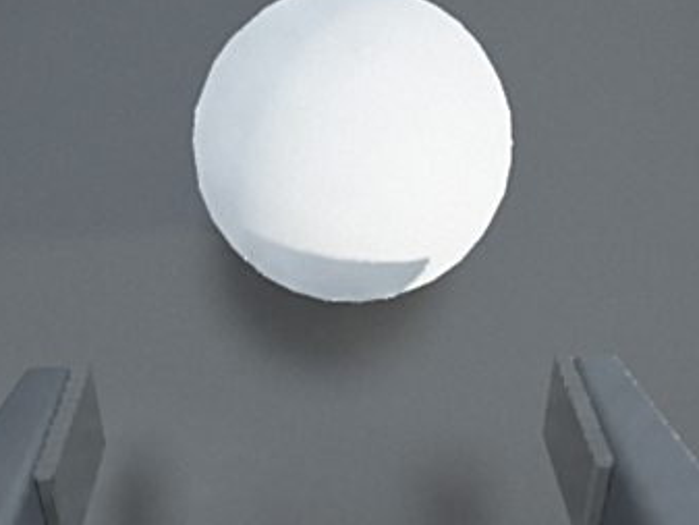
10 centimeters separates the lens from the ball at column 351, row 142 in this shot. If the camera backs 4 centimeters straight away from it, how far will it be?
14 centimeters
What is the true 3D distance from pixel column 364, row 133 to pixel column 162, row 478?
5.9 centimeters
